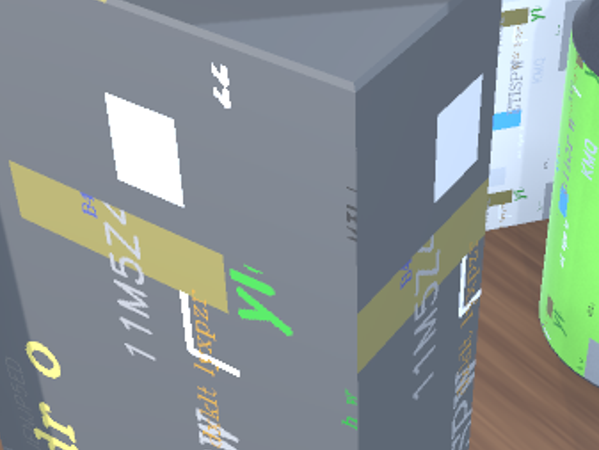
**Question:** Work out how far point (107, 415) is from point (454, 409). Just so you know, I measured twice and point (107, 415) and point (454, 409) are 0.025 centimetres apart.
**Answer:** That 0.025 centimetres doesn't fit this picture. I'd estimate 6.6 centimetres.

